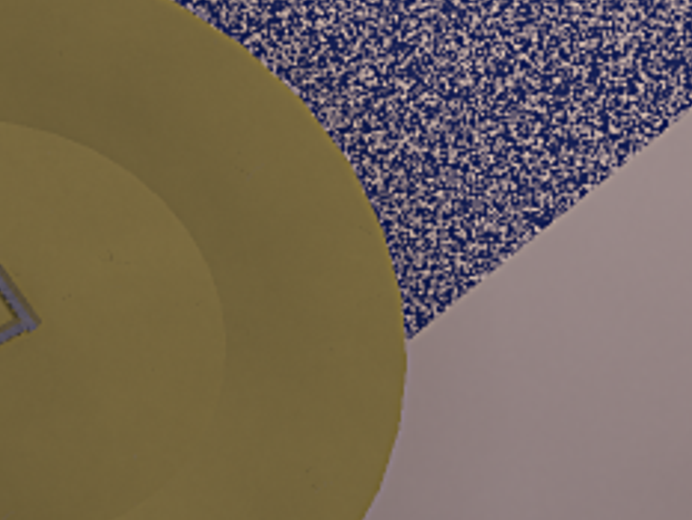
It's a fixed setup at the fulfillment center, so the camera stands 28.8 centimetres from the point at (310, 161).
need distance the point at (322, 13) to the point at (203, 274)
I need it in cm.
Roughly 7.5 cm
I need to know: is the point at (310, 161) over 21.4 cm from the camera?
Yes
